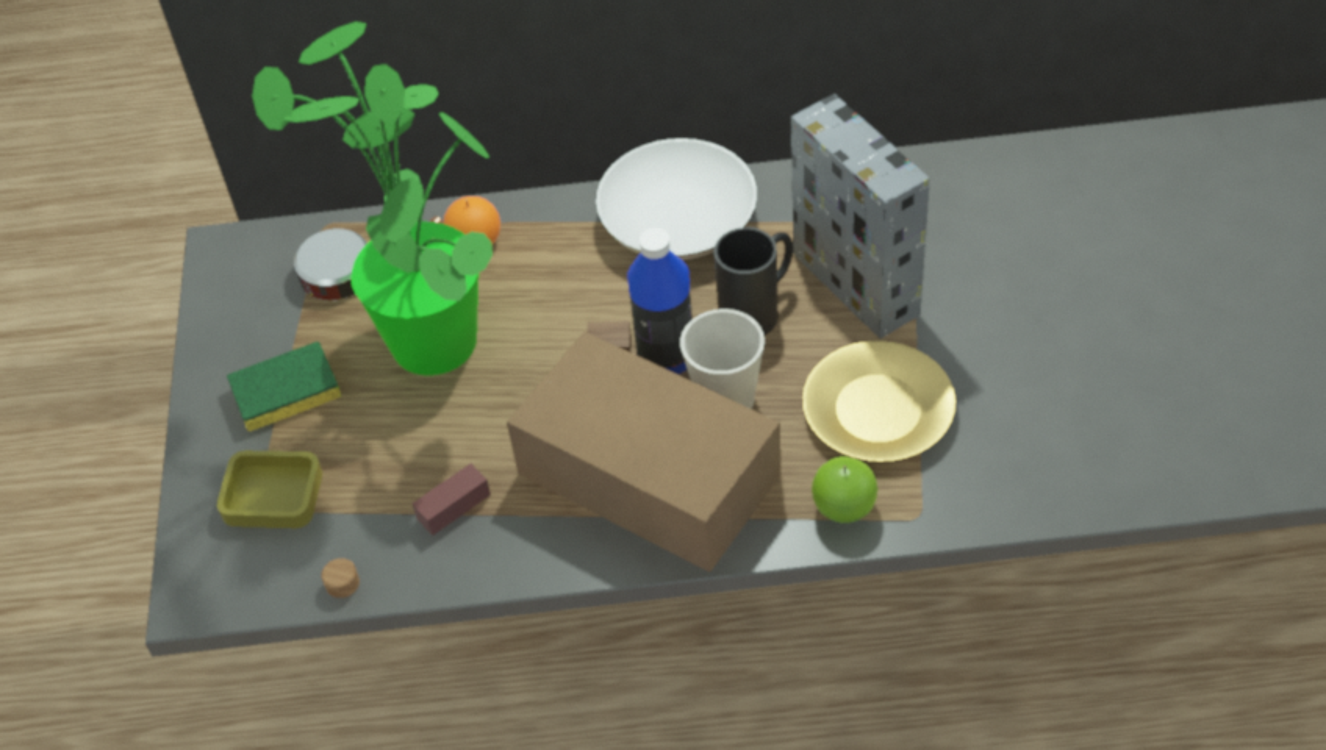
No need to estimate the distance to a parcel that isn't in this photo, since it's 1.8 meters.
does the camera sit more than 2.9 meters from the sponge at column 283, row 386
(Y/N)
N

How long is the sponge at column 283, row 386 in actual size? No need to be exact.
About 0.1 meters

